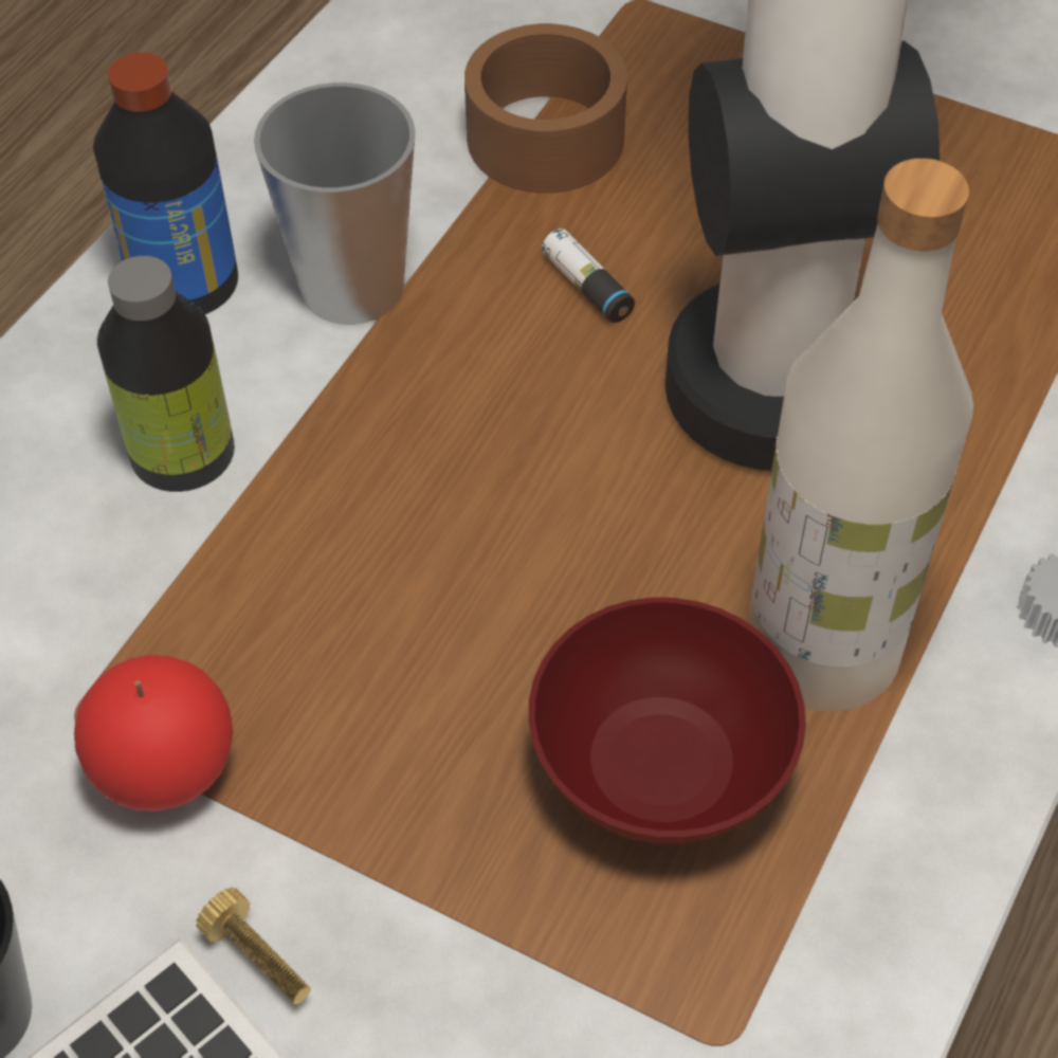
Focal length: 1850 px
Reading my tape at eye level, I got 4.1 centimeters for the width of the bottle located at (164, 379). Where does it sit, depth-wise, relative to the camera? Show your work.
Real size = 4.1 cm, as given
Edges: (109, 388), (216, 358)
Size in the image = sqrt((216 - 109)^2 + (388 - 358)^2) = 111 px
Distance from the camera = focal length * real size / size in the image = 1850 * 4.1 / 111 = 68.3 cm
